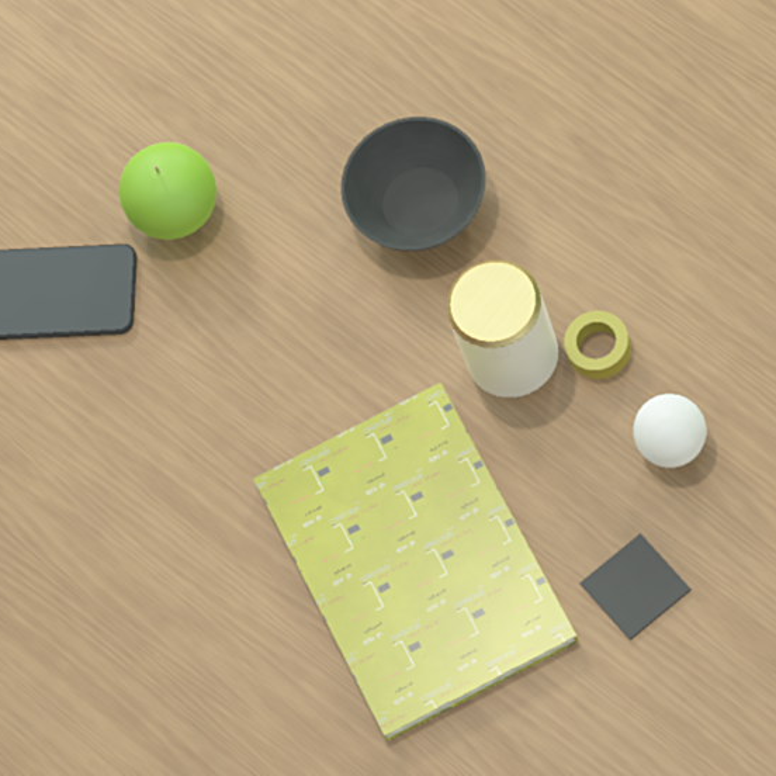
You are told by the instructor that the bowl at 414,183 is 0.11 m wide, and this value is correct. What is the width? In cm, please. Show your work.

True size ~ 11.0 cm (as stated)
No estimate is needed, so the answer is 11.0 cm.
